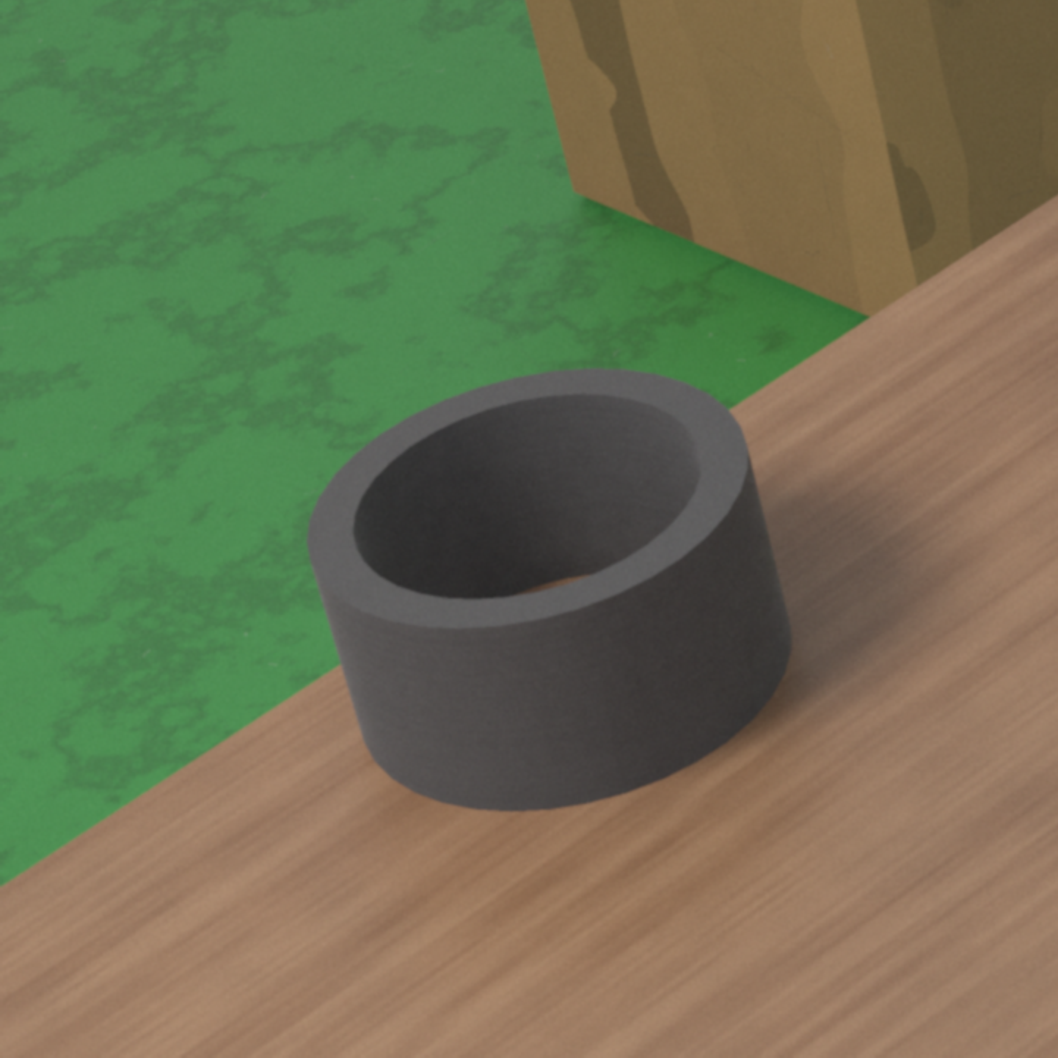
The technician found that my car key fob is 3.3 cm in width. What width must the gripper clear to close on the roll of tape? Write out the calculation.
Depth ≈ 115.6 cm
Edges: (334, 644), (768, 536)
Span in pixels = sqrt((768 - 334)^2 + (644 - 536)^2) = 447 px
Focal length ≈ 5460 px
Physical span = depth * span in pixels / focal length = 115.6 * 447 / 5460 = 9.5 cm
